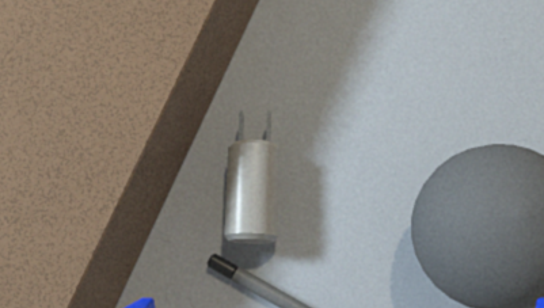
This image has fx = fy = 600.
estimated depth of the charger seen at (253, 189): 258 millimeters.
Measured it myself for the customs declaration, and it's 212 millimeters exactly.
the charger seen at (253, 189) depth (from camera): 212 millimeters.
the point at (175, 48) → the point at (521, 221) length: 121 millimeters.
